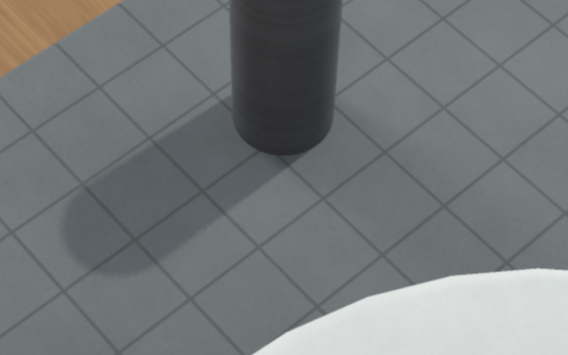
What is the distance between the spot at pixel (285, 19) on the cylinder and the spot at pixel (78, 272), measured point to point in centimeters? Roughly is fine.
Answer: Estimated: 7 cm.
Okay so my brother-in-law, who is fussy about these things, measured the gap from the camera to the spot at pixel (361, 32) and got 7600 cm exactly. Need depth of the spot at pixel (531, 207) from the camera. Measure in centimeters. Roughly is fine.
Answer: It's 32 cm away.
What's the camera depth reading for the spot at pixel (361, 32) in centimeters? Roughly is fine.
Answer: It looks closer to 35 cm, so I'd double-check that 7600 cm.
